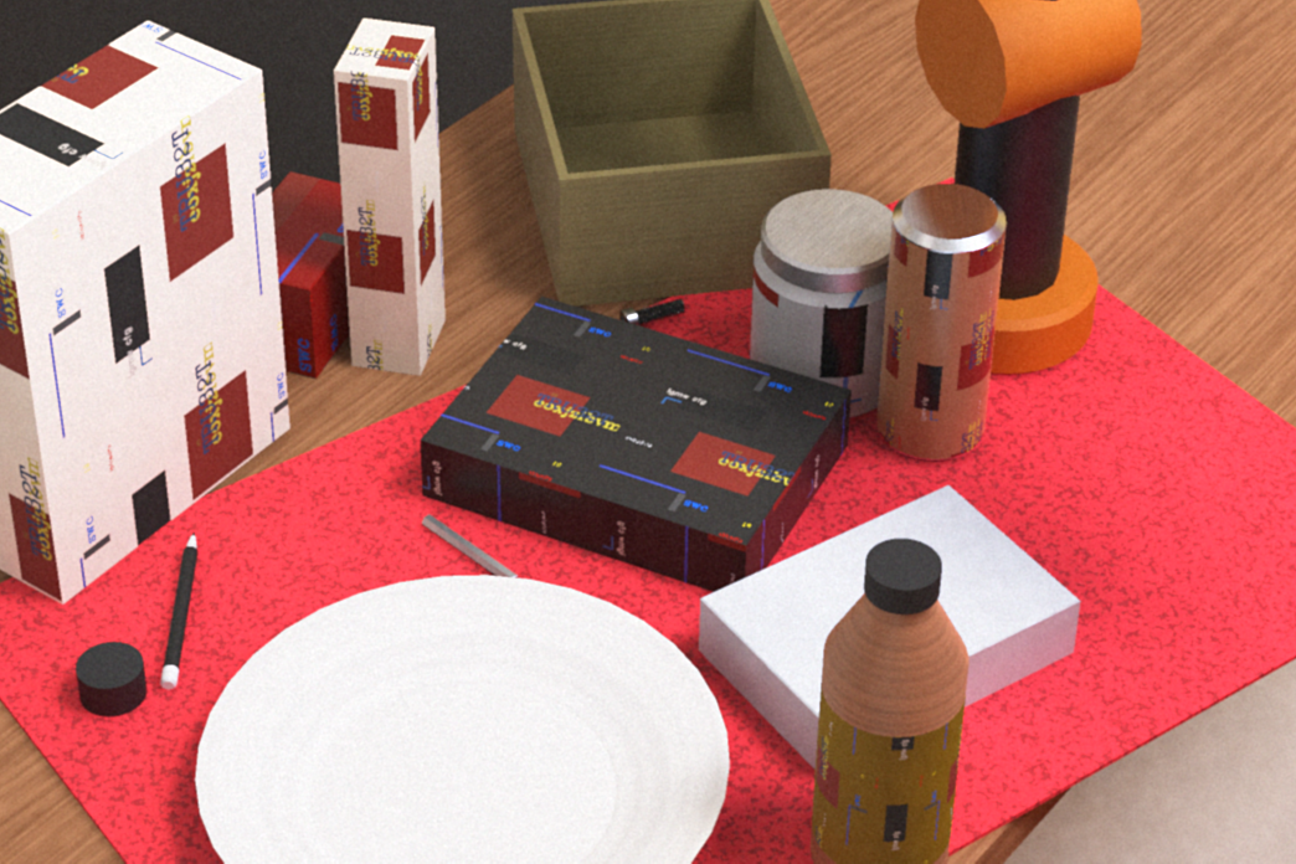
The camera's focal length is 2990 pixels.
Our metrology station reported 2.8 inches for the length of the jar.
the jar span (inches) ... 2.8
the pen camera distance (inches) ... 40.9
